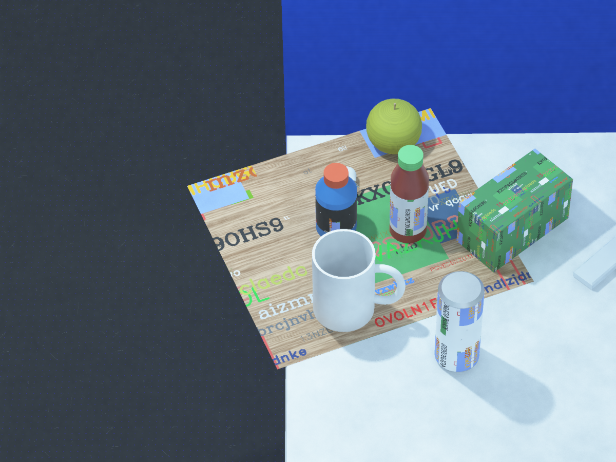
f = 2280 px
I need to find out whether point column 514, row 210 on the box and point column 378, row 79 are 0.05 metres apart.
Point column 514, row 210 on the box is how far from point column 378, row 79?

A string stretched from point column 514, row 210 on the box to point column 378, row 79 would measure 0.62 metres.

